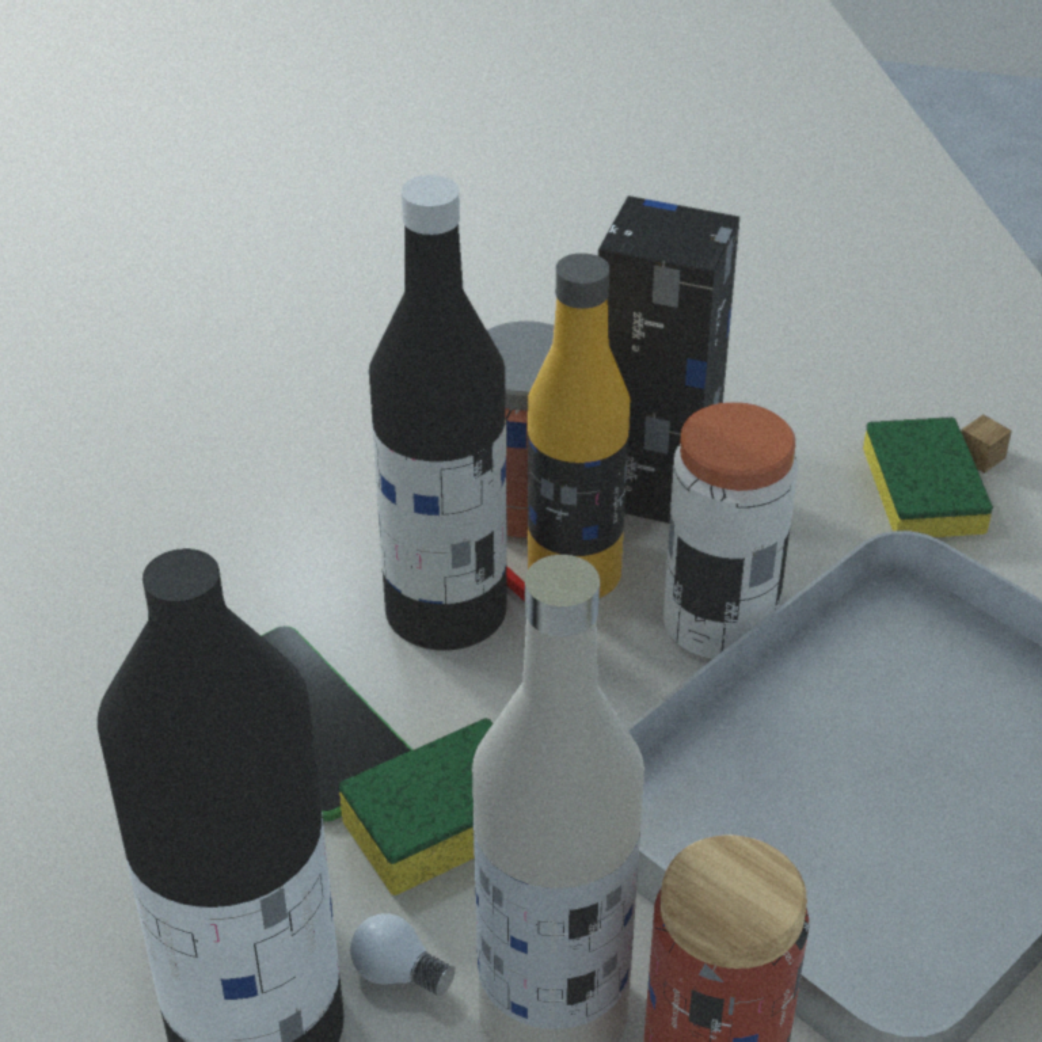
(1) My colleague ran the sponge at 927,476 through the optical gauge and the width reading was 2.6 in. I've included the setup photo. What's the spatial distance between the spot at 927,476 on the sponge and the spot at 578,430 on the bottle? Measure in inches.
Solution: 10.4 in
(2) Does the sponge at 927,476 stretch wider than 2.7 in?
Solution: no
